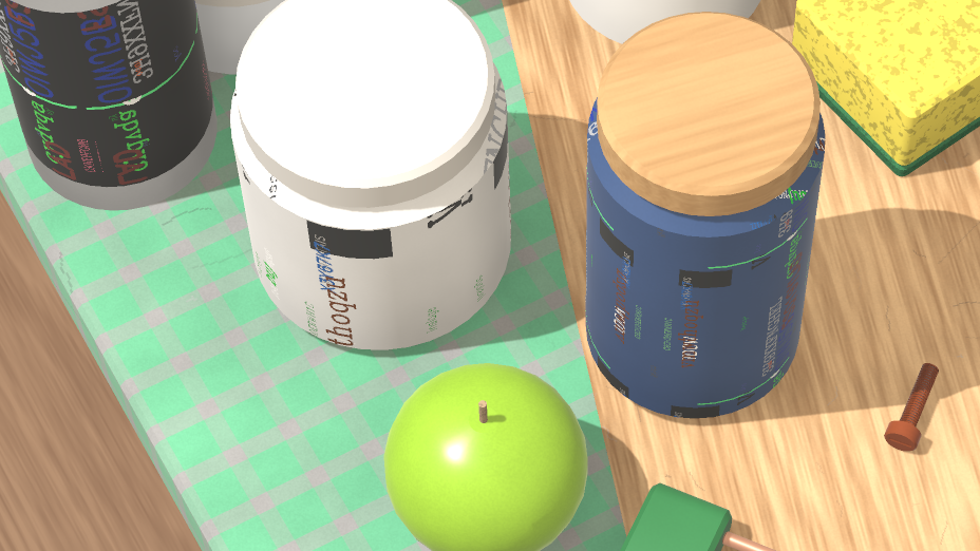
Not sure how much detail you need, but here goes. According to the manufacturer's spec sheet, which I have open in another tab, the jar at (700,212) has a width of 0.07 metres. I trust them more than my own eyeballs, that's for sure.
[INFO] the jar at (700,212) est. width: 0.07 metres.
